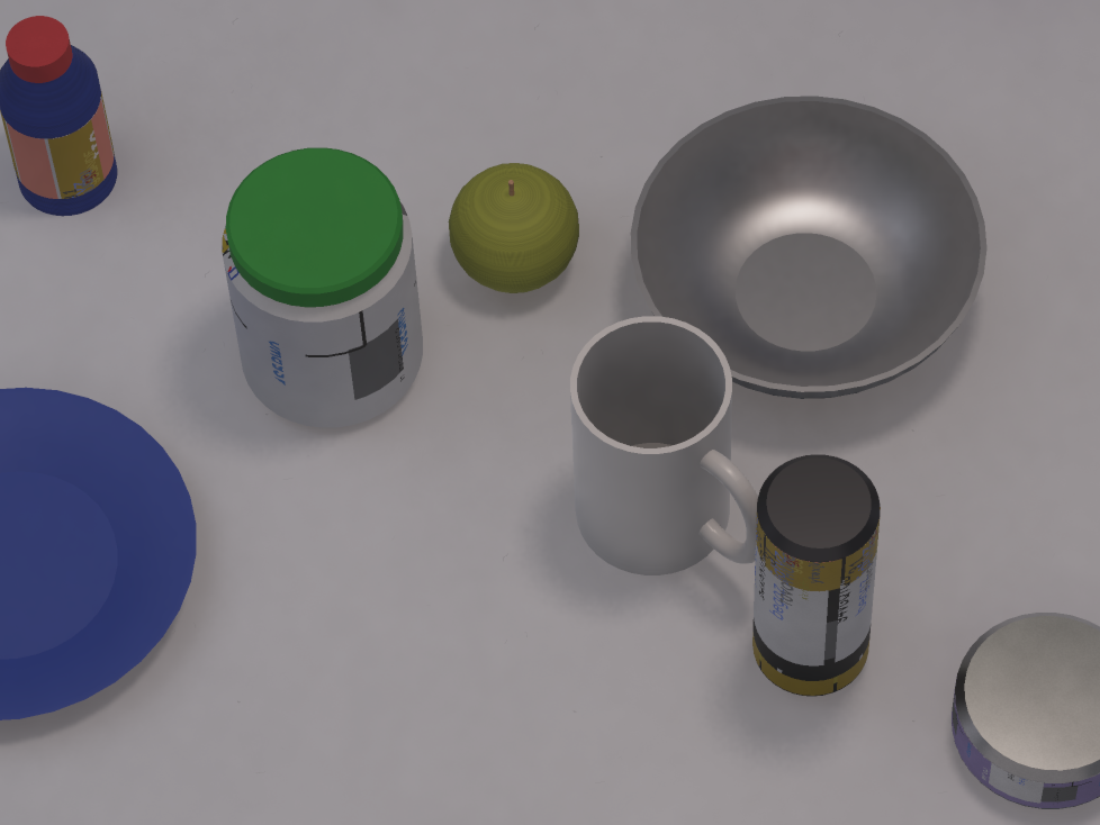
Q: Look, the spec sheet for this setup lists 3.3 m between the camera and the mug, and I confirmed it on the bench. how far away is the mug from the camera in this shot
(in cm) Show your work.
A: Depth = 330.0 cm (given)
There's nothing to calculate: the depth is 330.0 cm.
